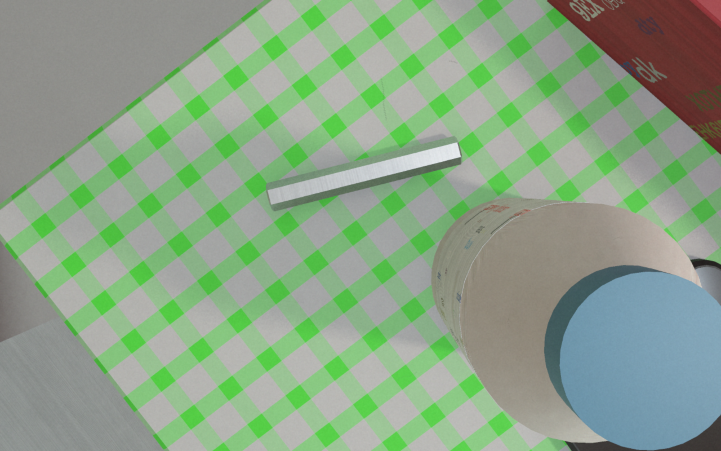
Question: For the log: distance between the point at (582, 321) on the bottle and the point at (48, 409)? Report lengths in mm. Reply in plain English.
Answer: The Euclidean distance from the point at (582, 321) on the bottle to the point at (48, 409) measures 657 millimetres.

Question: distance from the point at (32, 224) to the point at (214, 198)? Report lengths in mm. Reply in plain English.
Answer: From the point at (32, 224) to the point at (214, 198) it is 58 millimetres.

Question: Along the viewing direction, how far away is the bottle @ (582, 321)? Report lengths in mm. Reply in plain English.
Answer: The bottle @ (582, 321) sits 154 millimetres from the camera.

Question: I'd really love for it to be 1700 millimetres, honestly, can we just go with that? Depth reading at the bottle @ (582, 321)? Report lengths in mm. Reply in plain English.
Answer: The camera depth at the bottle @ (582, 321) is 154 millimetres.

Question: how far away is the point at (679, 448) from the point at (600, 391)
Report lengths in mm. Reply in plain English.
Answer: The distance from the point at (600, 391) to the point at (679, 448) is 150 millimetres.

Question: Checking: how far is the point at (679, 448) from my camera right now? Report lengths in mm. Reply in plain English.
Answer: The point at (679, 448) sits 286 millimetres from the camera.

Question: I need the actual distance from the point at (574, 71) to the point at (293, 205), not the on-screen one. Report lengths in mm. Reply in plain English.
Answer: Measured in 3D, the distance from the point at (574, 71) to the point at (293, 205) is 97 millimetres.

